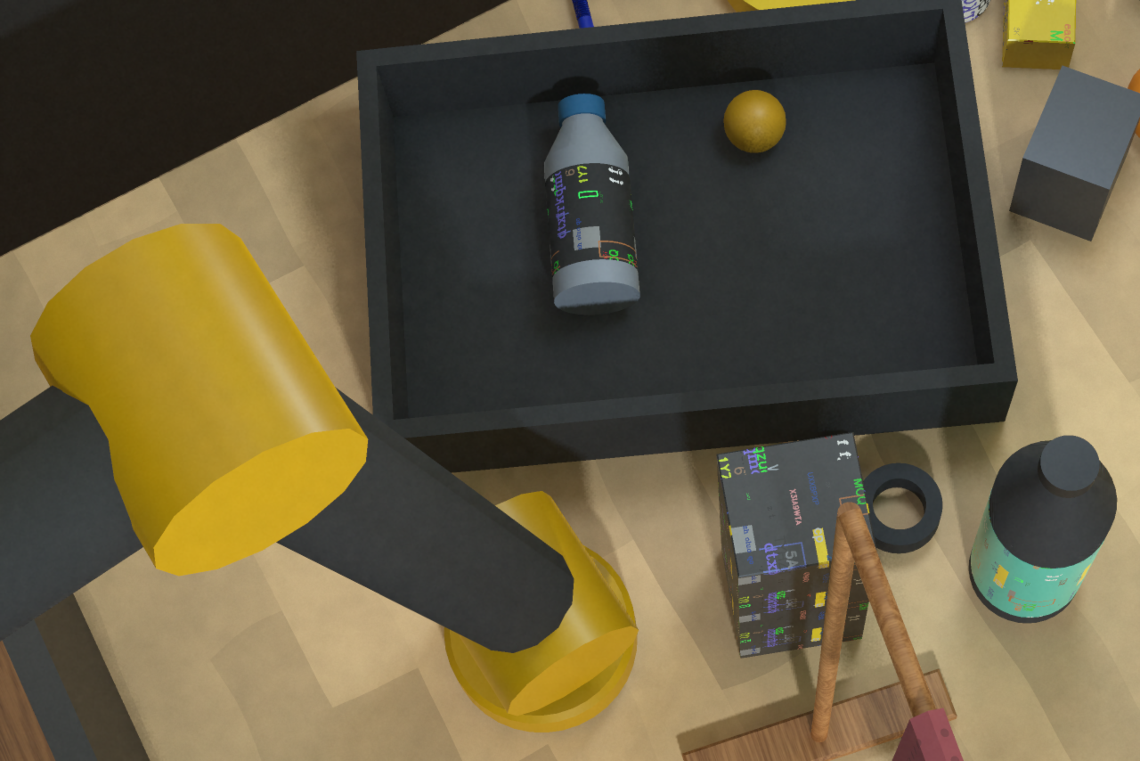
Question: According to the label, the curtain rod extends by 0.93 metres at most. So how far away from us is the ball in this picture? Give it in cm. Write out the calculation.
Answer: True size ≈ 3.9 cm
Edge pixels: (732, 143), (777, 99)
Apparent size = √((777 − 732)² + (143 − 99)²) = 63 px
Focal length ≈ 2280 px
Distance = focal length × true size / apparent size = 2280 × 3.9 / 63 = 141.1 cm
